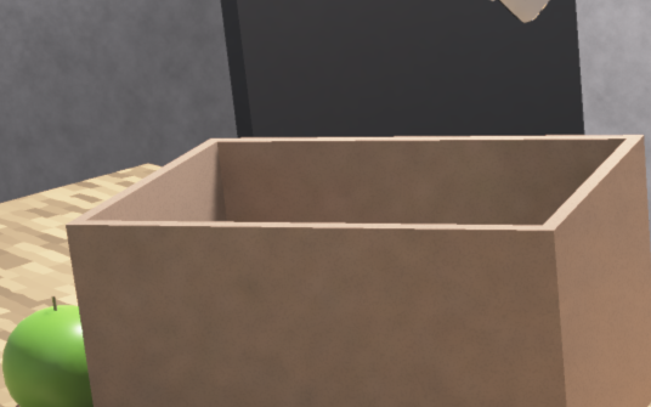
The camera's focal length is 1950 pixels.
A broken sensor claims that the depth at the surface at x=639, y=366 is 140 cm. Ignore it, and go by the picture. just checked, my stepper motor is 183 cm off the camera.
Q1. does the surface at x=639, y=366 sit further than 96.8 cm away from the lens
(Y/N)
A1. Y

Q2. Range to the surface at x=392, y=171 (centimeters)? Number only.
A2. 127.5

